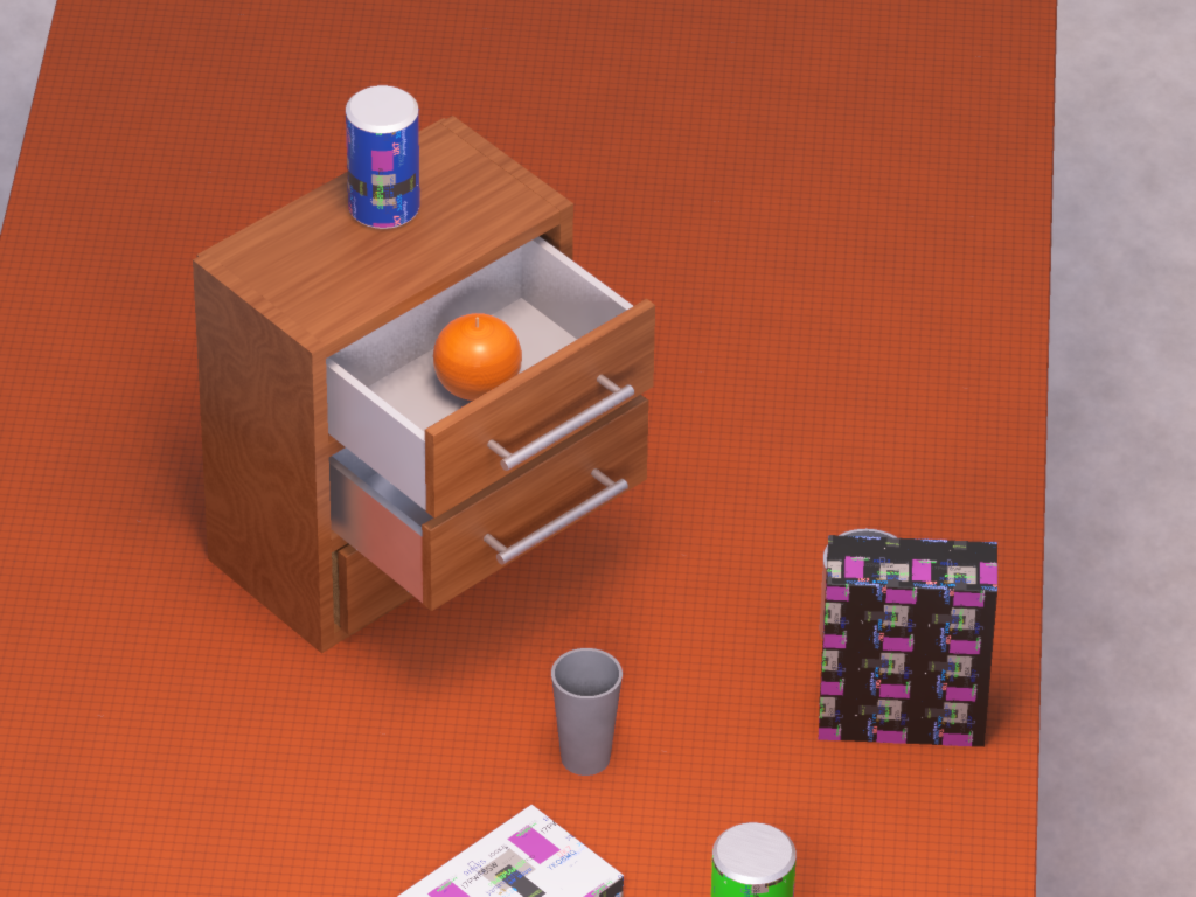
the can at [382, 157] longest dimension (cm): 13
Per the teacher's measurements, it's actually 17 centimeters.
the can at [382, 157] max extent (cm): 17
